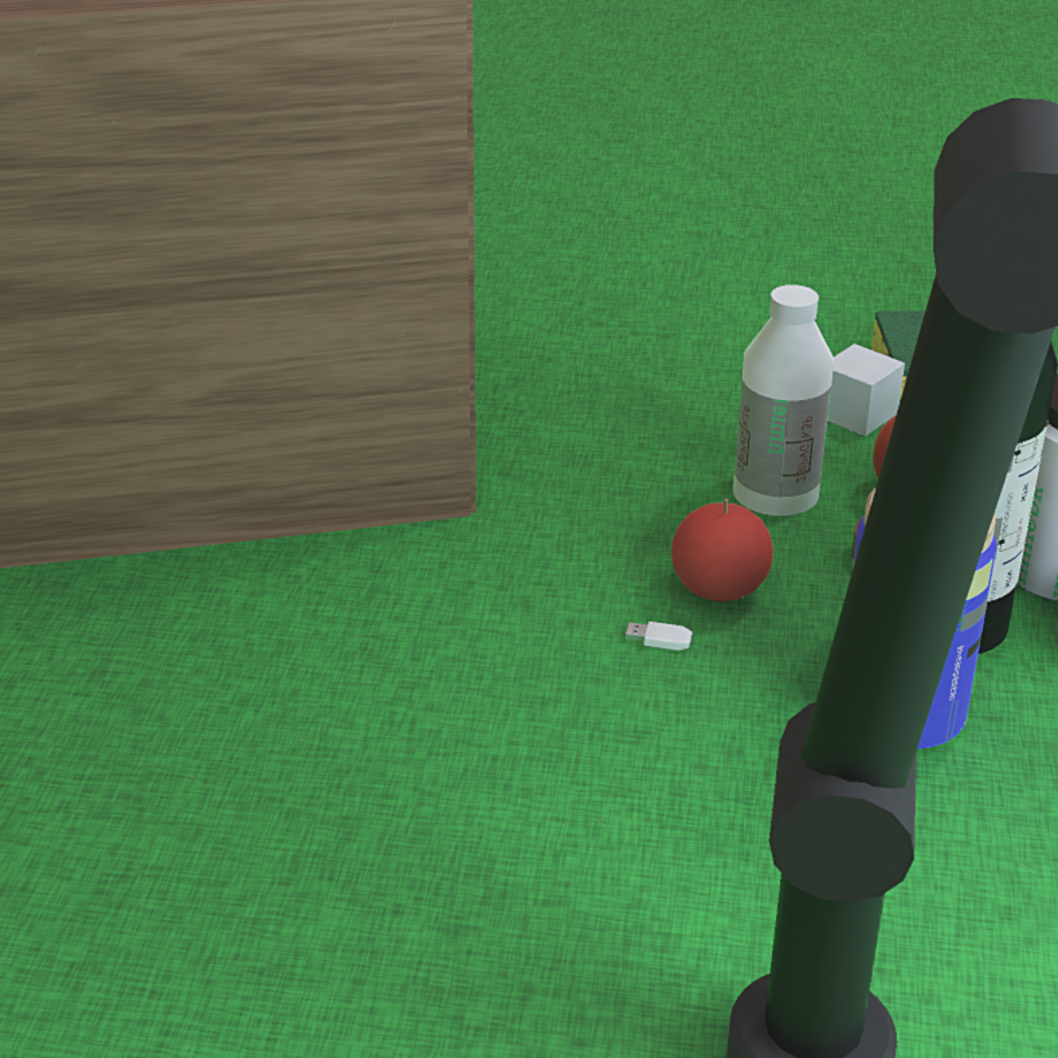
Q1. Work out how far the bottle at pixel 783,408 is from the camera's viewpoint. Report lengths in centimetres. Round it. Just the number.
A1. 125

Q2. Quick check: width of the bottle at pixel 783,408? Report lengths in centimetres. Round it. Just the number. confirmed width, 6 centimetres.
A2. 6

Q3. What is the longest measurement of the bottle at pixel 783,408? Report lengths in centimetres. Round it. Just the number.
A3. 16

